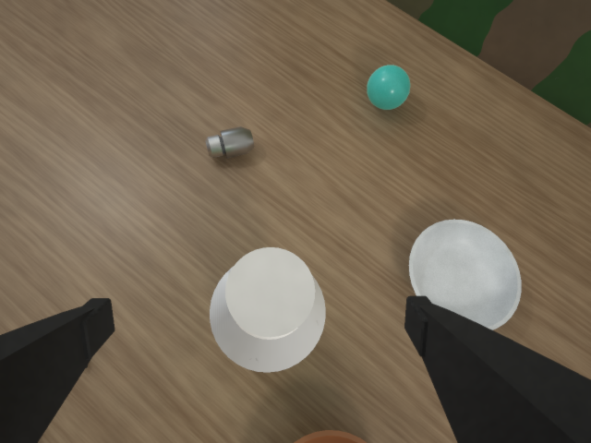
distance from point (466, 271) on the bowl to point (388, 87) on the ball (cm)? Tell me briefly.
I get 16.8 centimetres.
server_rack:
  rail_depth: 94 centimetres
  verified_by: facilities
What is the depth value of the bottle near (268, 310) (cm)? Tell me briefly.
12.4 centimetres or so.
